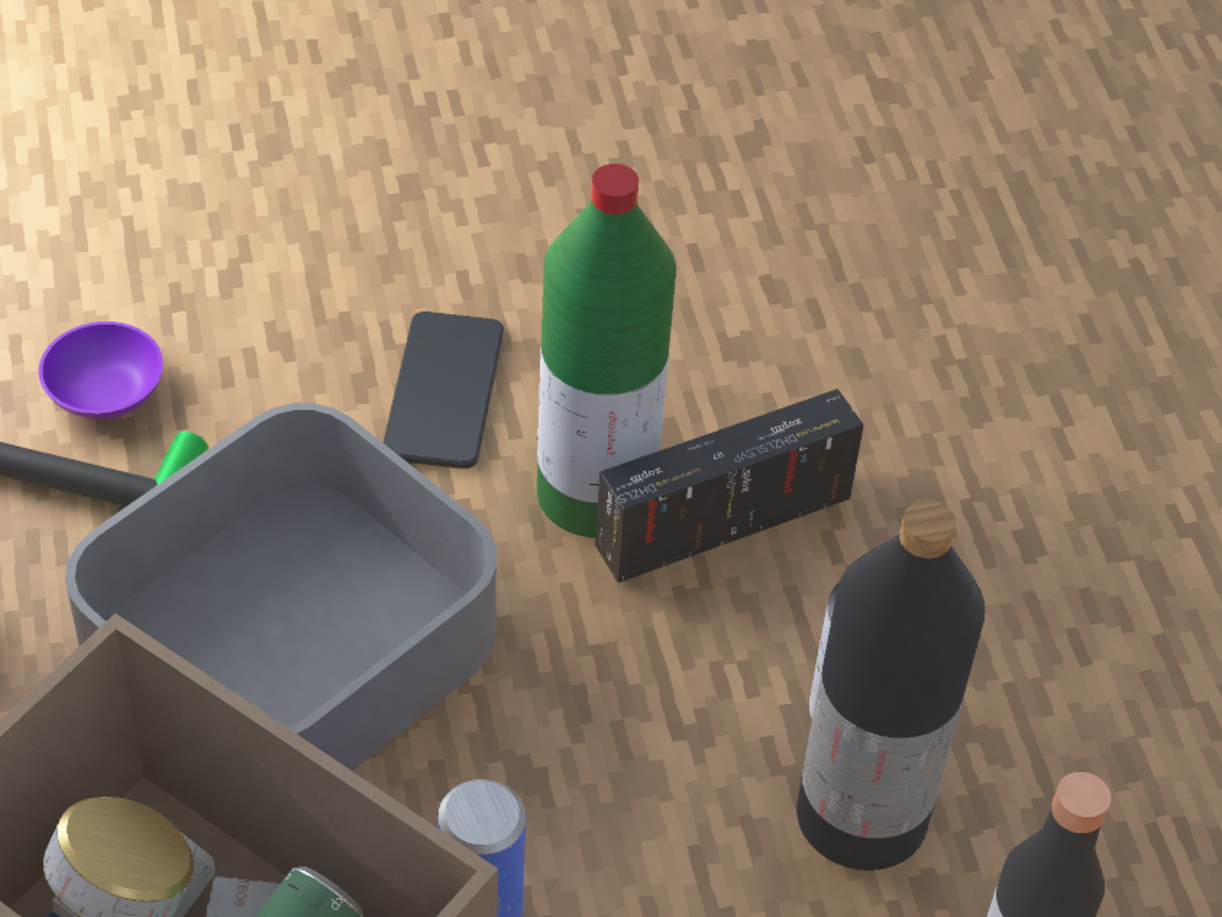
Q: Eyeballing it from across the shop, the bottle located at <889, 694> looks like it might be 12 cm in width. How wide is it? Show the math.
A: Distance from the camera: about 151.1 cm
Endpoints: (822, 665), (962, 703)
Apparent size = sqrt((962 - 822)^2 + (703 - 665)^2) = 145 px
Focal length: about 2500 px
True size = distance from the camera * apparent size / focal length = 151.1 * 145 / 2500 = 8.8 cm
